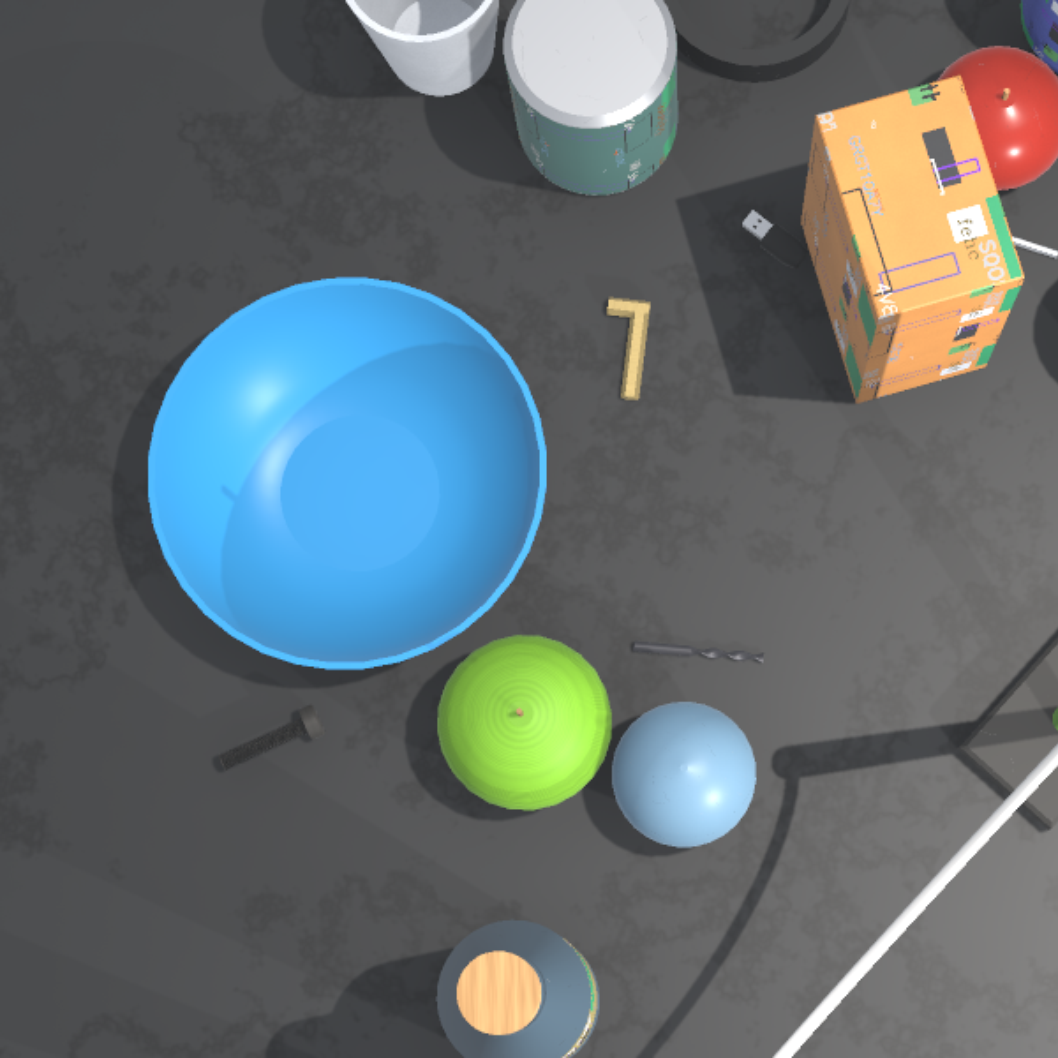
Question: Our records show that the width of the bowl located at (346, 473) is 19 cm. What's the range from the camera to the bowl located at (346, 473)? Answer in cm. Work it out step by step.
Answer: Actual span = 19.0 cm (your figure)
Endpoints: (149, 473), (545, 473)
Apparent span = 545 - 149 = 396 px
Focal length ~ 2980 px
Distance from the camera = focal length * actual span / apparent span = 2980 * 19.0 / 396 = 143.0 cm
